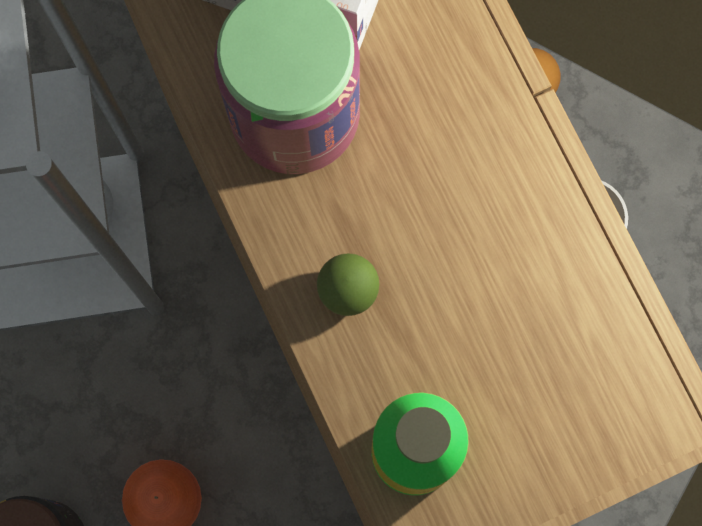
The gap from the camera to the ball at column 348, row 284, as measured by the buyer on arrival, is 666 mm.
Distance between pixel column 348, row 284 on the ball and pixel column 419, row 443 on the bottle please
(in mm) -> Pixel column 348, row 284 on the ball and pixel column 419, row 443 on the bottle are 109 mm apart.
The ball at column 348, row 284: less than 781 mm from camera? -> yes
